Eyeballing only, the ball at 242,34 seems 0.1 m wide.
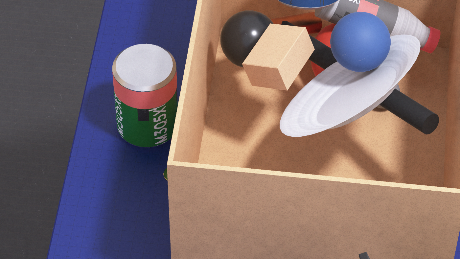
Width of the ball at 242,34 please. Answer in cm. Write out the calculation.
Depth ≈ 177.5 cm
Endpoints: (226, 56), (257, 11)
Size in pixels = √((257 − 226)² + (56 − 11)²) = 55 px
Focal length ≈ 1560 px
Real size = depth × size in pixels ÷ focal length = 177.5 × 55 ÷ 1560 = 6.3 cm
